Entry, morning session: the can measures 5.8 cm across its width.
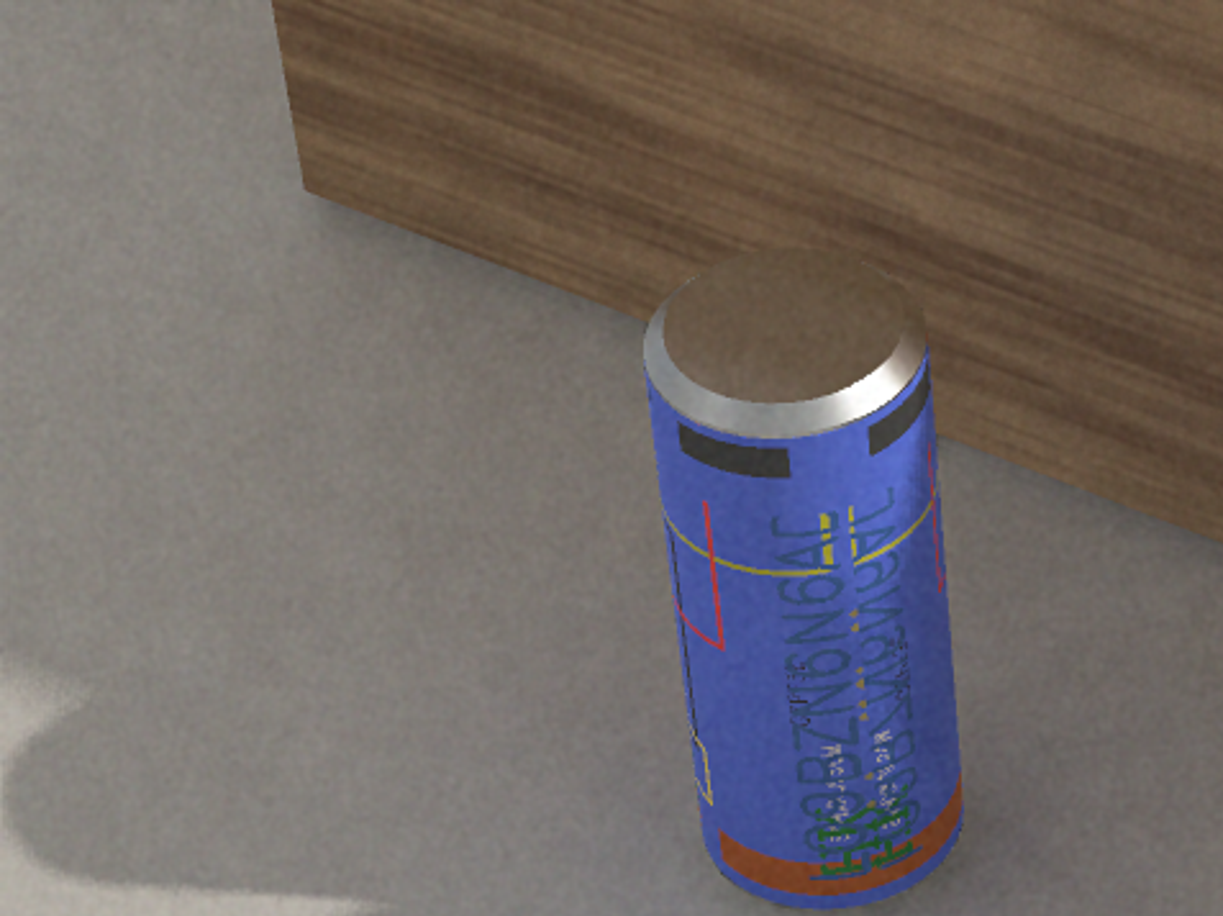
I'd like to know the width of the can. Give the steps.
True size = 5.8 cm (your figure)
No estimate is needed, so the answer is 5.8 cm.
